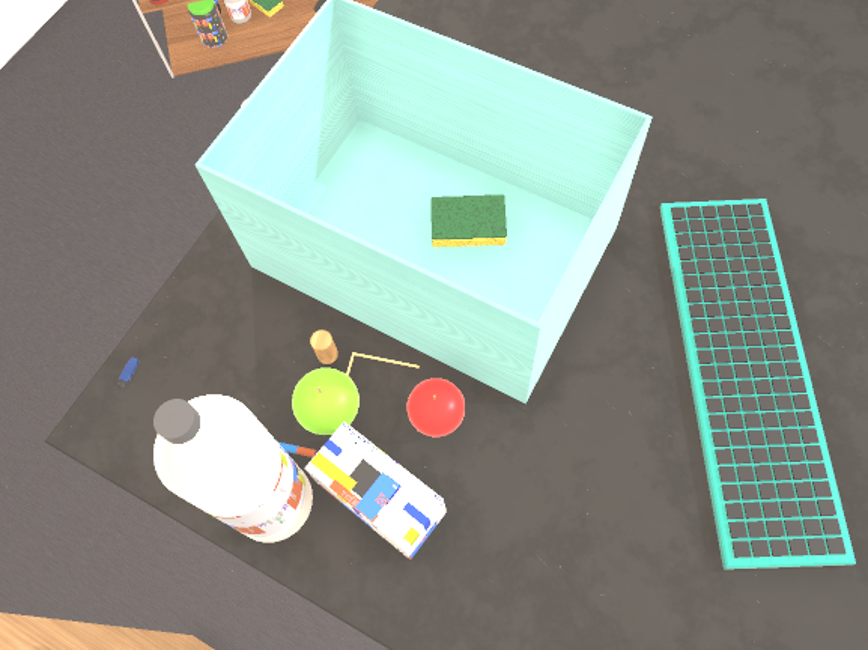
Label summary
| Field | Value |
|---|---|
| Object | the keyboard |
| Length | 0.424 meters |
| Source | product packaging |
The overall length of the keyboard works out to 0.424 meters.
